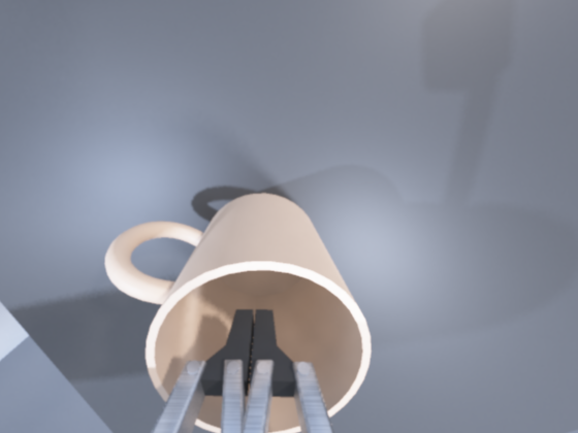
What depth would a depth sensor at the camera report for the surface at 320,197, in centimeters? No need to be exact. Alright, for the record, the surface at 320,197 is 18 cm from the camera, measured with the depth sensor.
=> 18 cm.
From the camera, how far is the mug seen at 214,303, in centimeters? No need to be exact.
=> 16 cm.
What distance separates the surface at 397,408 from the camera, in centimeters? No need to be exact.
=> That's 25 cm.
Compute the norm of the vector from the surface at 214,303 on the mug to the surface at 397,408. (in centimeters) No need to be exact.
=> I get 21 cm.
